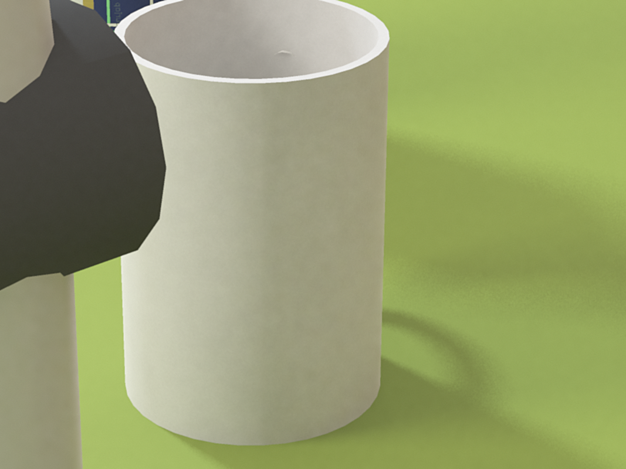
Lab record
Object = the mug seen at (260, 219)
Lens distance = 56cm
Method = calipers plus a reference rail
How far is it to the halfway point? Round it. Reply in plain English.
That comes to 28cm.

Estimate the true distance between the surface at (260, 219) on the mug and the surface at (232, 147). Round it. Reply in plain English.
It comes to 2cm.

